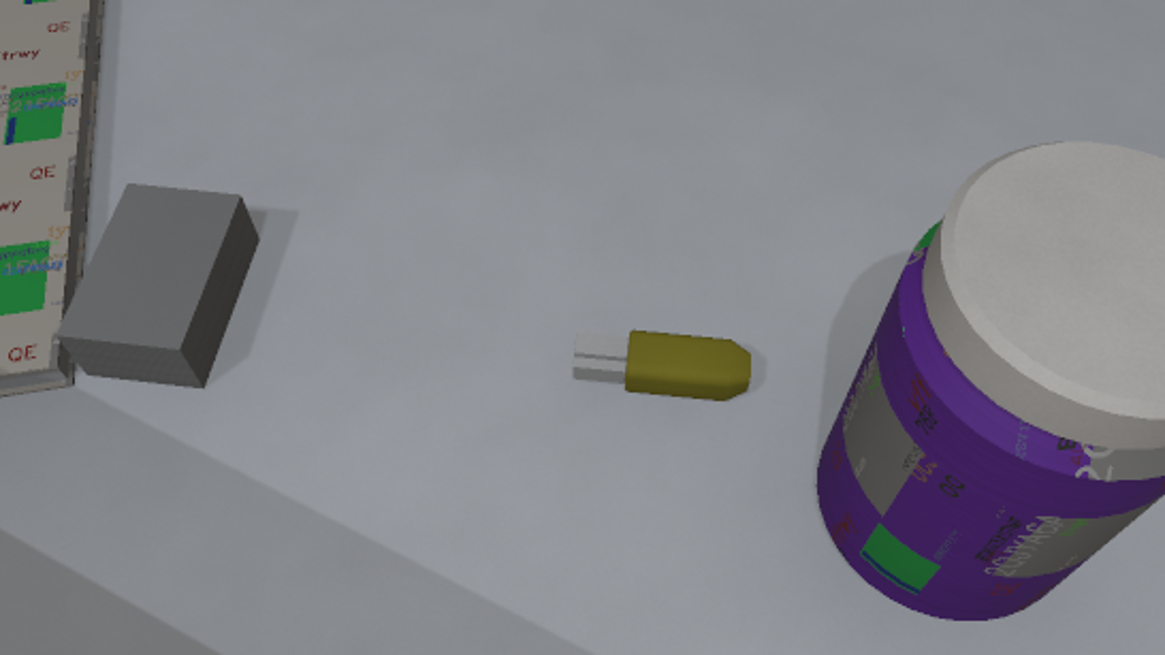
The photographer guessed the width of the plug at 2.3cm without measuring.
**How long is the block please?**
~5.9cm

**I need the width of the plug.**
~1.7cm

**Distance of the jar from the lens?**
~17.1cm

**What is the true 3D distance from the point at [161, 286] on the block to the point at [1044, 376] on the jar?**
~22.7cm

